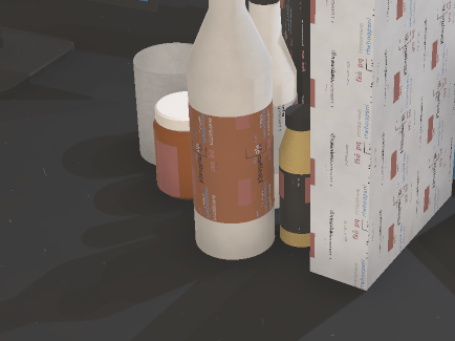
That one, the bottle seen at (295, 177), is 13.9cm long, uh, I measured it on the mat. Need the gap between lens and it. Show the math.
Actual size ≈ 13.9 cm (from the question)
Opposite edges: (294, 105), (294, 246)
Apparent size = 246 - 105 = 141 px
Focal length ≈ 1100 px
Distance = focal length × actual size / apparent size = 1100 × 13.9 / 141 = 108.4 cm
